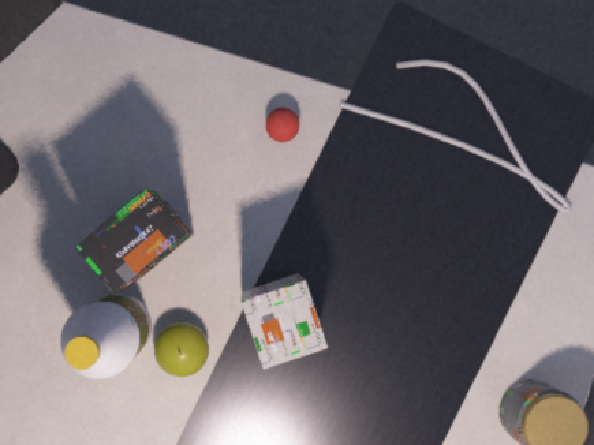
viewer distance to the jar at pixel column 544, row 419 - 122cm.
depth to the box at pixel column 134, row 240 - 113.6cm.
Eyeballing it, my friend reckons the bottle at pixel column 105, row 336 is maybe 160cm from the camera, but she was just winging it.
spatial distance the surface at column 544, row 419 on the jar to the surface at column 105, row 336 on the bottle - 47.8cm.
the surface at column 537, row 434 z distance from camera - 122cm.
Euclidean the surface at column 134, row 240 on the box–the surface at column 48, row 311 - 23.4cm.
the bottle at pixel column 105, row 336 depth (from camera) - 108.2cm.
